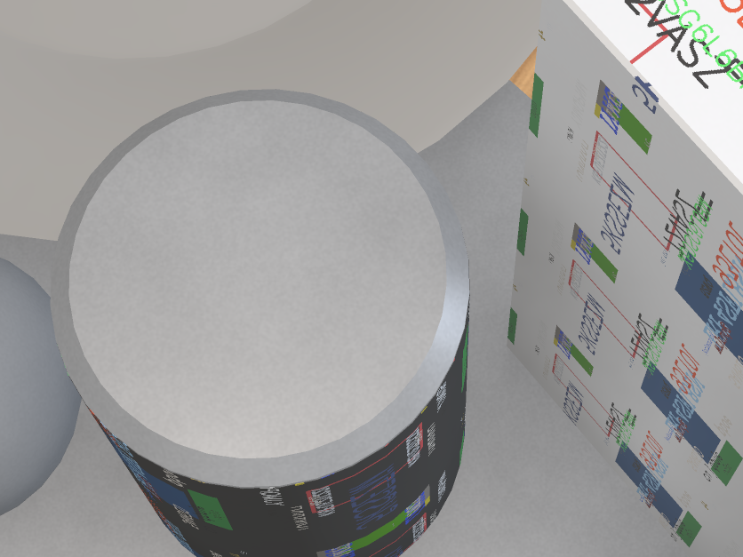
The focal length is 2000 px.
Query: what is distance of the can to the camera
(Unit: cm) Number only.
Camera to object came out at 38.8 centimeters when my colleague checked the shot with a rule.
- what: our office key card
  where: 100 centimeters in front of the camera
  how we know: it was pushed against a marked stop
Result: 38.8
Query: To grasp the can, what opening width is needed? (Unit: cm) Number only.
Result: 8.1
